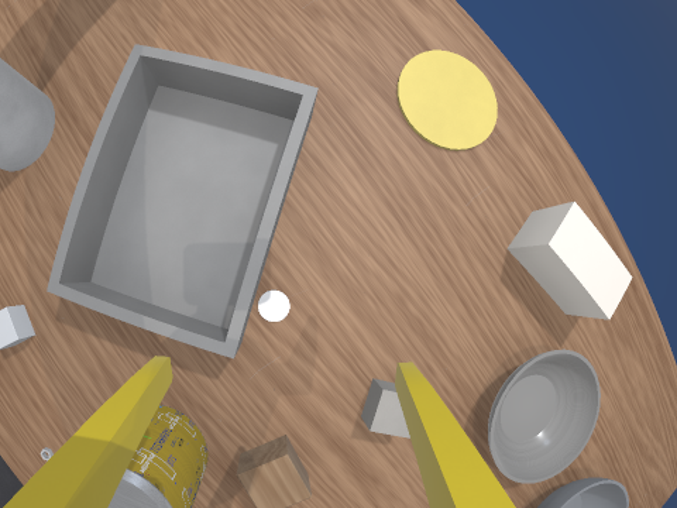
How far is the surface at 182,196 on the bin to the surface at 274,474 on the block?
0.201 m.
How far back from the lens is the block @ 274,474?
0.244 m.
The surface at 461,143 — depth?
0.309 m.
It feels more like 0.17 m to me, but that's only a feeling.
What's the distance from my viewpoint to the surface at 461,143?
0.309 m.
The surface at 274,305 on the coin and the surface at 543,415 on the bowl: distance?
0.247 m.
